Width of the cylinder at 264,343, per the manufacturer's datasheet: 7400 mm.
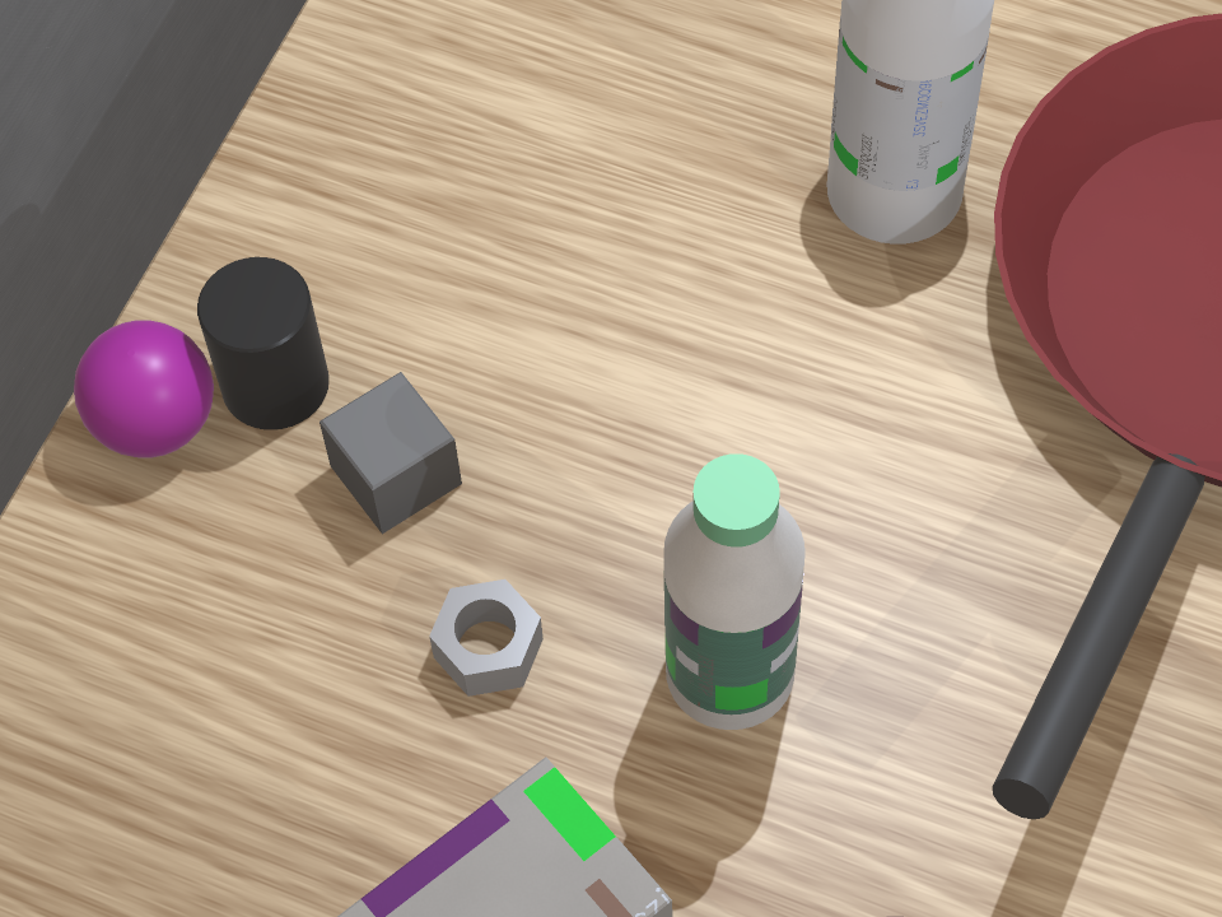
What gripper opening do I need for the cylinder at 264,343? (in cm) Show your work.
7400 mm can't be right, so I'll go by the picture.
Distance ≈ 103.9 cm
Edge pixels: (210, 359), (317, 328)
Span in pixels = sqrt((317 - 210)^2 + (359 - 328)^2) = 111 px
Focal length ≈ 2560 px
Physical span = distance * span in pixels / focal length = 103.9 * 111 / 2560 = 4.5 cm
